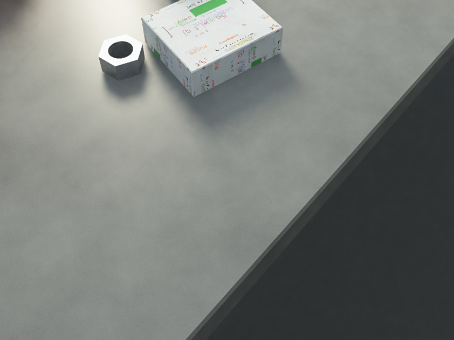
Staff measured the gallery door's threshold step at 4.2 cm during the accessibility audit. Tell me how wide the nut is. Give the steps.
Distance ≈ 47.2 cm
Edges: (100, 63), (143, 51)
Size in the image = √((143 − 100)² + (63 − 51)²) = 45 px
Focal length ≈ 590 px
True size = distance × size in the image / focal length = 47.2 × 45 / 590 = 3.6 cm
